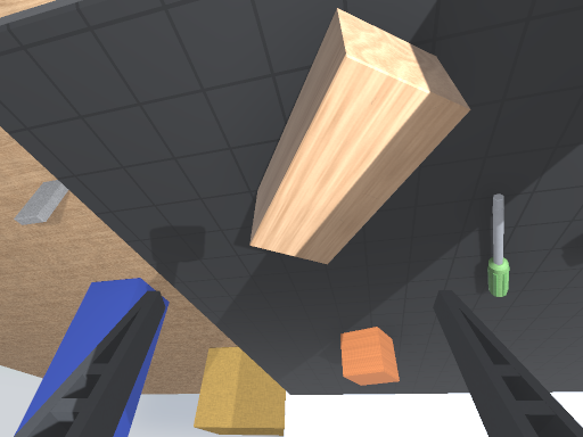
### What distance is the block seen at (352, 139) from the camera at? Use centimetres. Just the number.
12.2

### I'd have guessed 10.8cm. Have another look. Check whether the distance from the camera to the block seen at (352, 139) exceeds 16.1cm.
No

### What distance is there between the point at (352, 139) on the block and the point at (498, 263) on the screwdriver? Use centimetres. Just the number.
20.6

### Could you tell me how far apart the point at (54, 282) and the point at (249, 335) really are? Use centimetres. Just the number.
217.1

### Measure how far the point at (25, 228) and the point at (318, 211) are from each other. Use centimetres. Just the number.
194.2

